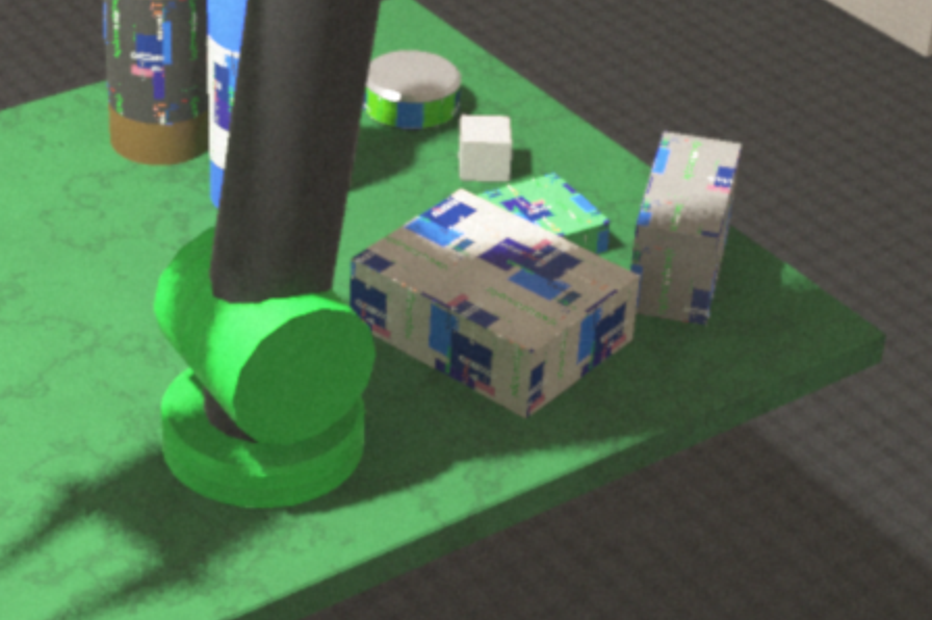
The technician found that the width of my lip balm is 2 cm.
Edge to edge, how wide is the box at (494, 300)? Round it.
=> 19 cm.
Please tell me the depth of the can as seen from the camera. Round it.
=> 180 cm.
